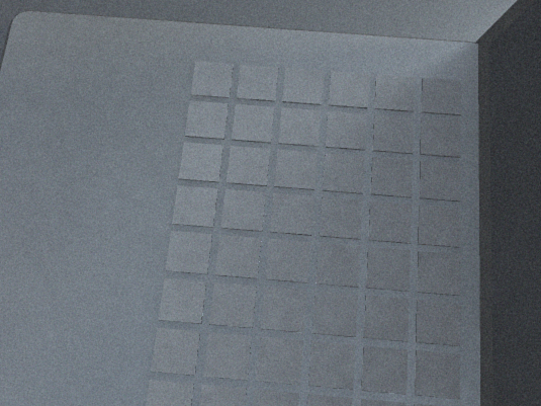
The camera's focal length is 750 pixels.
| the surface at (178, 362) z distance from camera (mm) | 271 |
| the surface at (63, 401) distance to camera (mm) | 267 |
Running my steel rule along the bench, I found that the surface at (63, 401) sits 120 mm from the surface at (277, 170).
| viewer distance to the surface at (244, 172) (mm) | 304 |
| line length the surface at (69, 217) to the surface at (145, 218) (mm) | 30 |
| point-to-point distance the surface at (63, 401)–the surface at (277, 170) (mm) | 120 |
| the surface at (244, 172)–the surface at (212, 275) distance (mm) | 44 |
